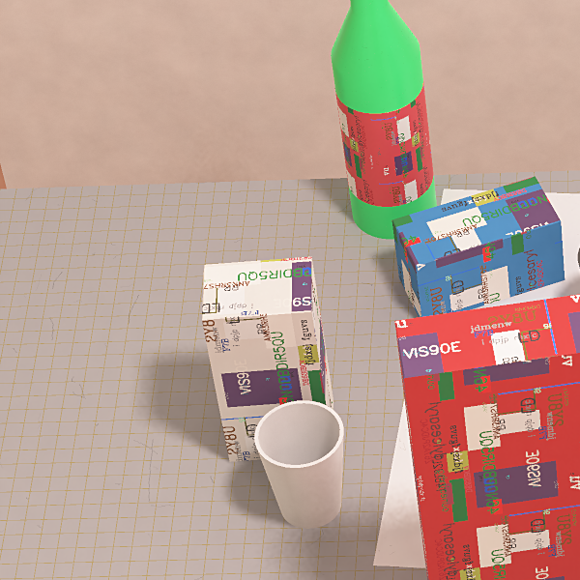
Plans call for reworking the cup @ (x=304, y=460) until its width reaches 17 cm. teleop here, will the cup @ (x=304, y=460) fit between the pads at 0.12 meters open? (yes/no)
yes
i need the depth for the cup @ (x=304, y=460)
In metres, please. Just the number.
2.36
